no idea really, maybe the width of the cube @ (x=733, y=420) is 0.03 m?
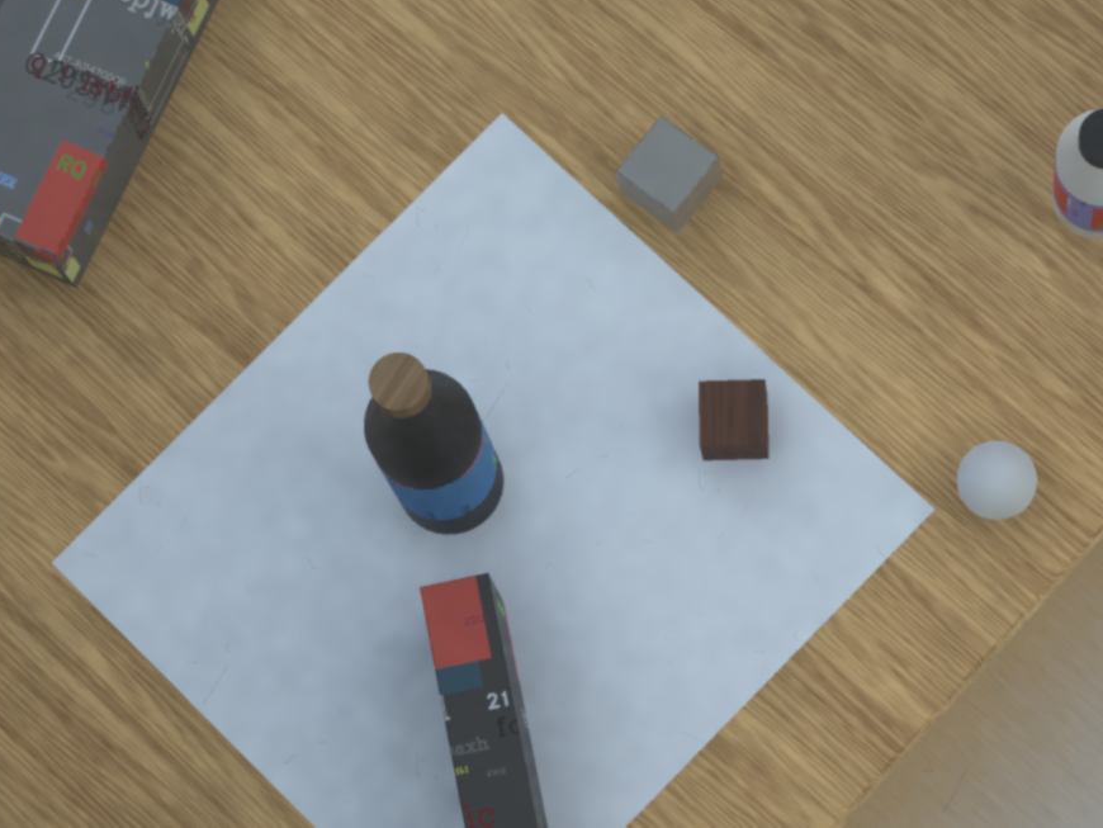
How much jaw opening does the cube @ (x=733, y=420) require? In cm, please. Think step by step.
Distance from the camera ≈ 219.3 cm
Edge pixels: (698, 420), (767, 419)
Size in pixels = sqrt((767 - 698)^2 + (420 - 419)^2) = 69 px
Focal length ≈ 4040 px
Real size = distance from the camera * size in pixels / focal length = 219.3 * 69 / 4040 = 3.7 cm
